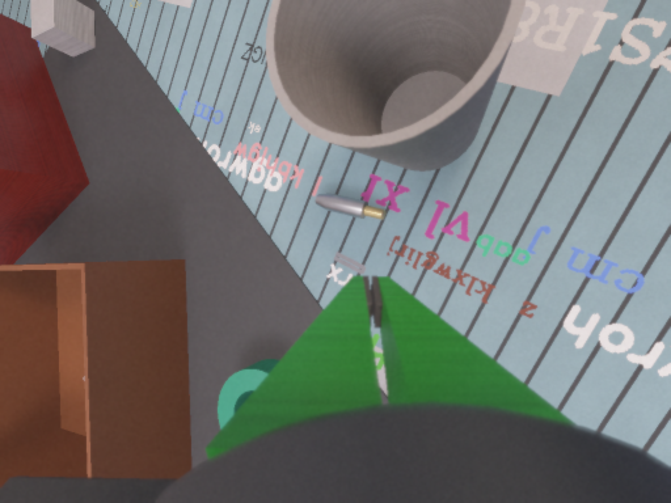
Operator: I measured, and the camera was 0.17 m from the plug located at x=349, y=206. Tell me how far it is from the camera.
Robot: 0.17 m
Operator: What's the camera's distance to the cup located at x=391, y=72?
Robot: 0.154 m
